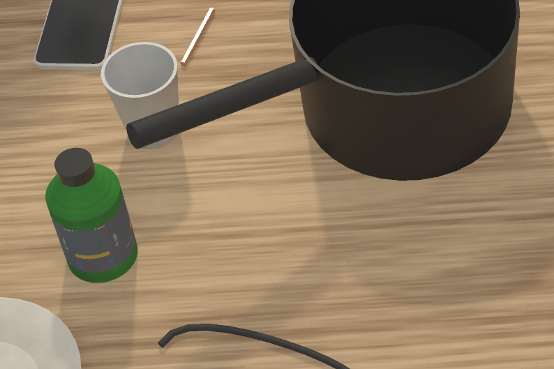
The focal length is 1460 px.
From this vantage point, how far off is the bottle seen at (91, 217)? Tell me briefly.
Its depth is about 117 centimetres.

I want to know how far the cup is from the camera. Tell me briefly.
132.5 centimetres.

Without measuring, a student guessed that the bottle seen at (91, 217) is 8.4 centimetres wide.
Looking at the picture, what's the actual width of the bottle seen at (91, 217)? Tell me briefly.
It's about 5.9 centimetres across.

